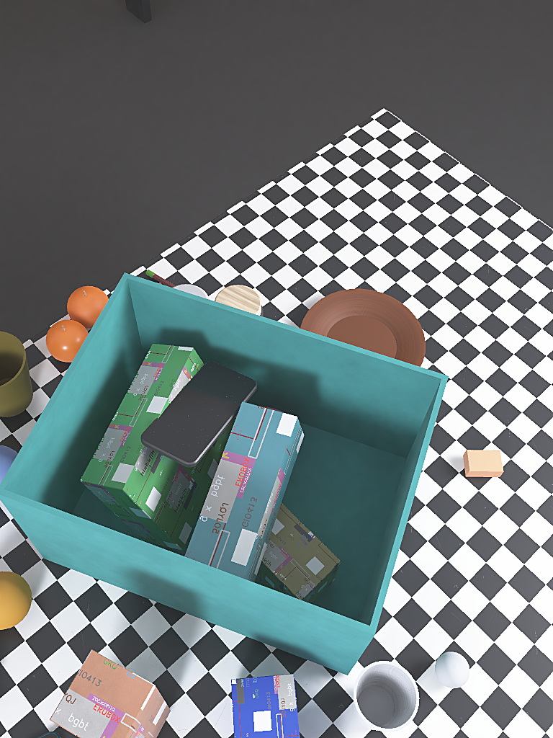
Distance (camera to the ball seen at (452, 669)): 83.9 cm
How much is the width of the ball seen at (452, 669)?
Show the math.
Depth = 83.9 cm, as given
Opposite edges: (435, 669), (469, 669)
Apparent span = 469 − 435 = 34 px
Focal length ≈ 770 px
True span = depth × apparent span / focal length = 83.9 × 34 / 770 = 3.7 cm
